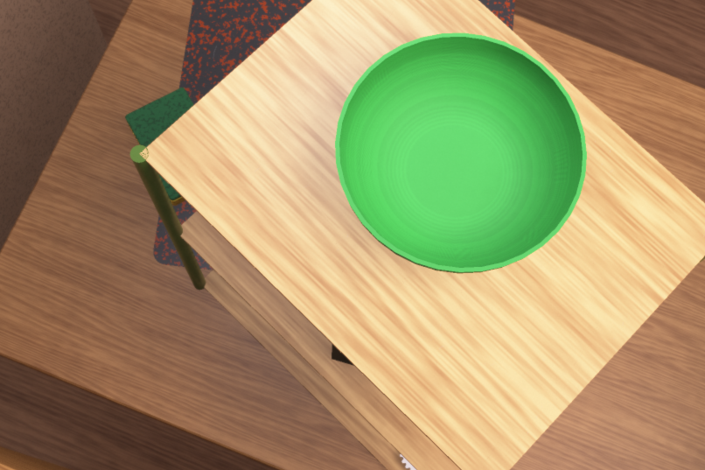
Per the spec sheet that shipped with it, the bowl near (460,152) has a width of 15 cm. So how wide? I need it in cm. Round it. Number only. 15
